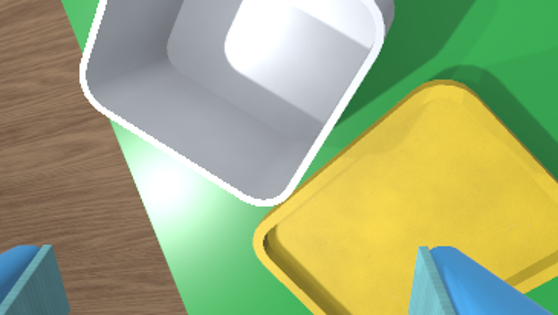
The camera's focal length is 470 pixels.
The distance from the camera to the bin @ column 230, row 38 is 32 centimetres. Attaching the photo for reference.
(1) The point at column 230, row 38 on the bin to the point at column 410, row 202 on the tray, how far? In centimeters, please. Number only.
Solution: 16.8
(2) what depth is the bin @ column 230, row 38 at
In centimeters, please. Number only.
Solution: 32
